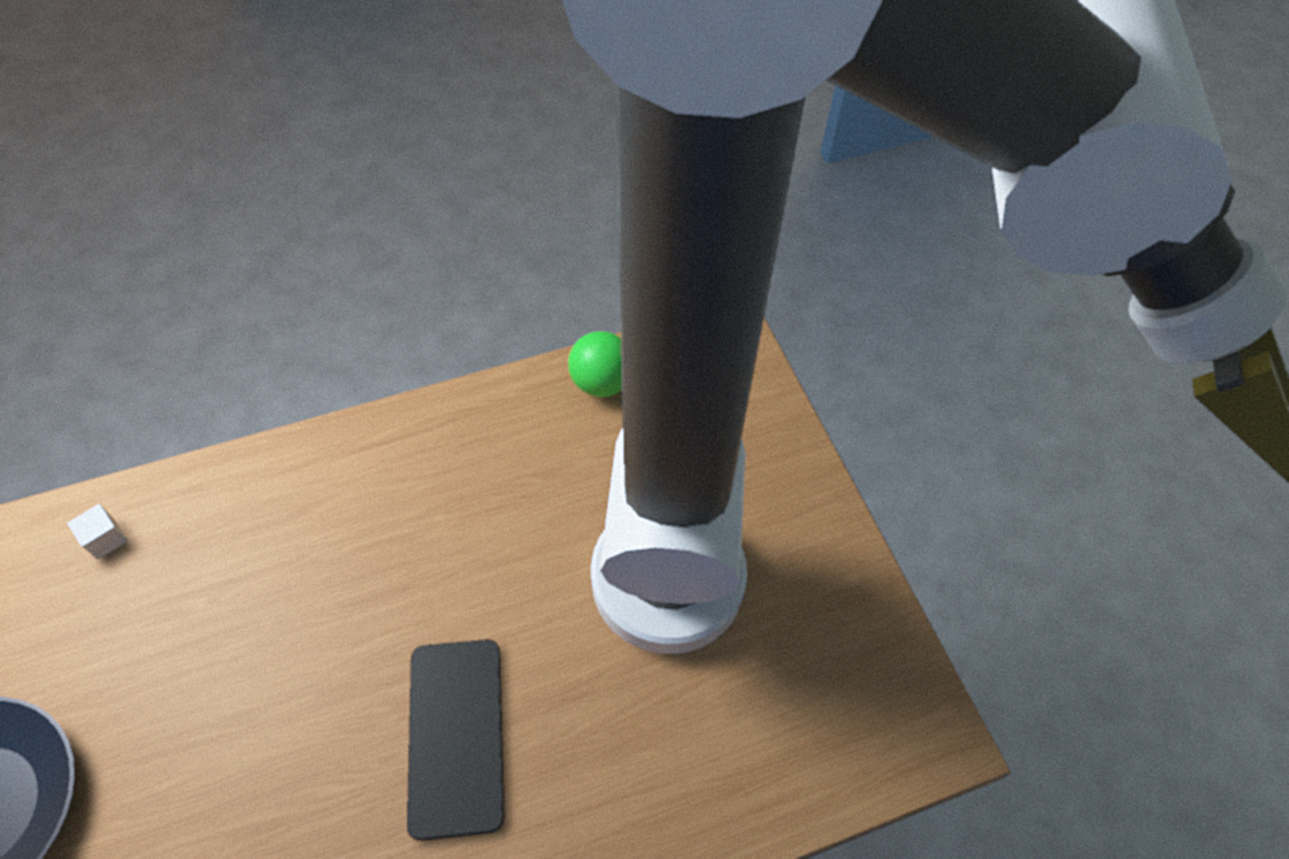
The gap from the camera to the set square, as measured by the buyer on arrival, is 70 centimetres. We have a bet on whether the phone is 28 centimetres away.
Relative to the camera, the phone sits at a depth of 80 centimetres.
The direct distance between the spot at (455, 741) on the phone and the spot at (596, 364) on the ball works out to 37 centimetres.
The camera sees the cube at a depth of 86 centimetres.
